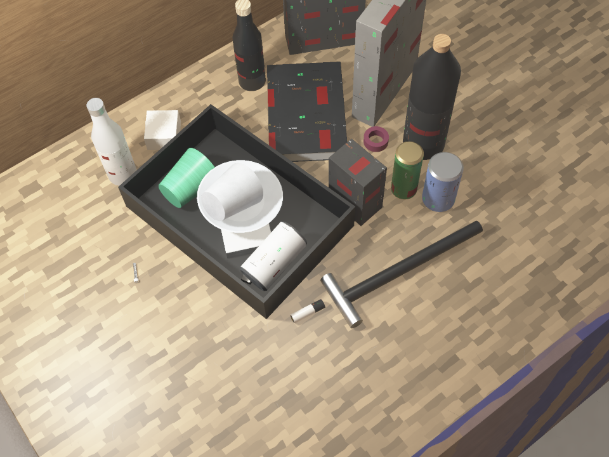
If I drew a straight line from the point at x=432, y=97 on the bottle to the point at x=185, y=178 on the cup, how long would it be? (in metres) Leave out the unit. 0.49
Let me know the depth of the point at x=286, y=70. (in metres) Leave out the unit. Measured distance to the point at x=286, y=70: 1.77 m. 1.77
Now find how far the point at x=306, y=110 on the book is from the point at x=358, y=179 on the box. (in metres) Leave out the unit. 0.29
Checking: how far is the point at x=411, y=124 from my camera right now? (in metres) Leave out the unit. 1.61
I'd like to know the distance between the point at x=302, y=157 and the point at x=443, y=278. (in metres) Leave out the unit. 0.38
